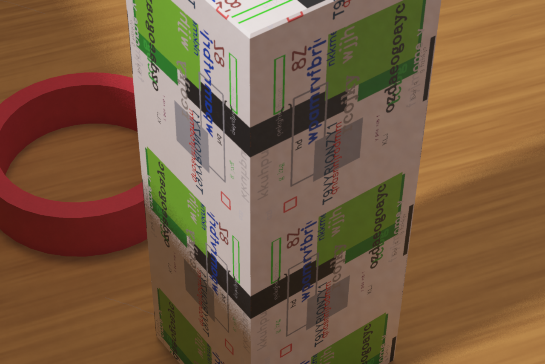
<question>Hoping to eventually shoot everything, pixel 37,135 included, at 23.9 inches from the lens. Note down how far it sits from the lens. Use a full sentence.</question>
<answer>The camera sees pixel 37,135 at a depth of 22.8 inches.</answer>
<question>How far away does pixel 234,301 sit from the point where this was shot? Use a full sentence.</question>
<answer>Pixel 234,301 has a depth from the camera of 16.1 inches.</answer>
